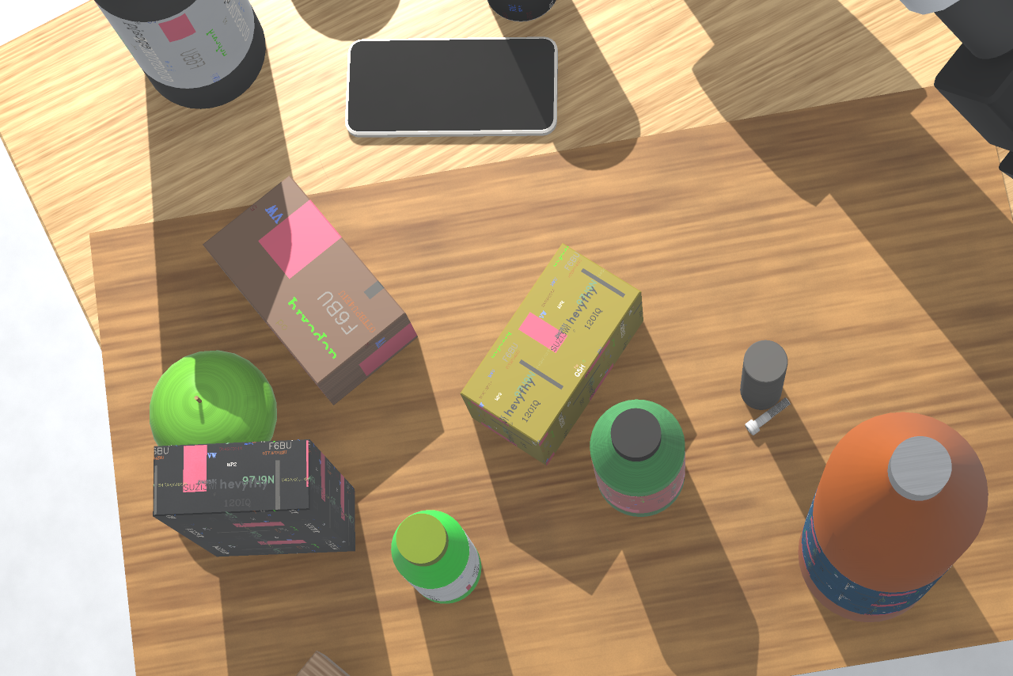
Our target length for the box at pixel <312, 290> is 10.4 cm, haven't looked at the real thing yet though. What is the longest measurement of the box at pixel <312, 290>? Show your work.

Depth ≈ 134.7 cm
Opposite edges: (247, 209), (377, 369)
Size in pixels = sqrt((377 - 247)^2 + (369 - 209)^2) = 206 px
Focal length ≈ 2040 px
Real size = depth * size in pixels / focal length = 134.7 * 206 / 2040 = 13.6 cm
